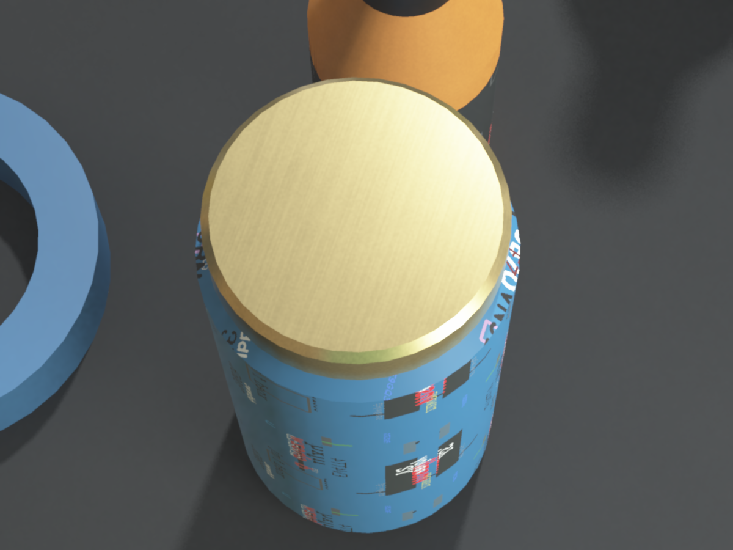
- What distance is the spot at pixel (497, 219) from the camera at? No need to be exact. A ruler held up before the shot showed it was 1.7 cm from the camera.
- It looks closer to 38 cm, so I'd double-check that 1.7 cm.
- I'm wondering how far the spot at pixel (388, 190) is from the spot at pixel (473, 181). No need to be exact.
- I'd say 2 cm.
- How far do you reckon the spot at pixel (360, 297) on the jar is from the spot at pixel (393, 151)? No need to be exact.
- Around 4 cm, point to point.
